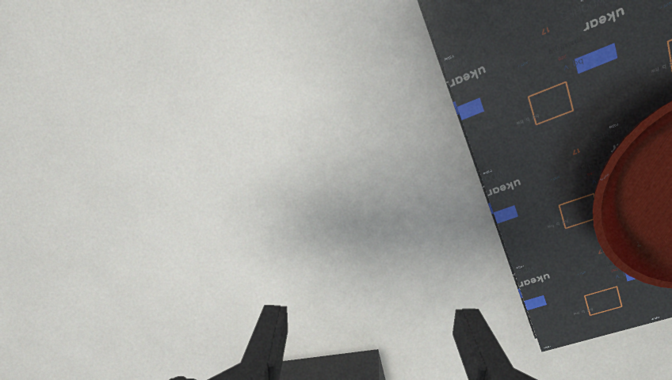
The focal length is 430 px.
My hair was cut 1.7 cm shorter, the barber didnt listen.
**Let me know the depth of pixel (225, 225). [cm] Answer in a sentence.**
The distance between the lens and pixel (225, 225) is 21 cm.

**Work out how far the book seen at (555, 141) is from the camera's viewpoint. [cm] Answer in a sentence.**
The range from the camera to the book seen at (555, 141) is 17 cm.

